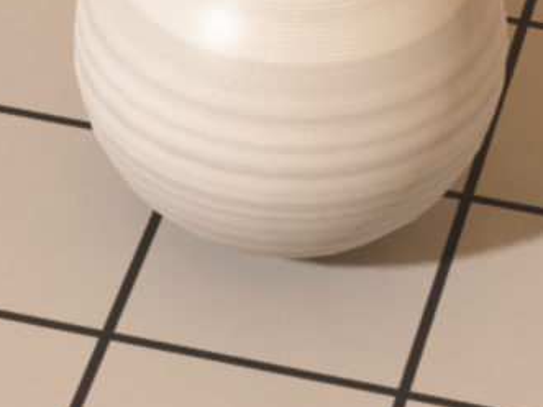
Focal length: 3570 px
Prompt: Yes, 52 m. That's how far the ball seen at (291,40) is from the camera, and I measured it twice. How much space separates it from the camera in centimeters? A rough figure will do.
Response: That 52 m doesn't fit this picture. I'd estimate 52cm.

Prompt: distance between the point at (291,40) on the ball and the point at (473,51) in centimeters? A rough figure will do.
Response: 3cm

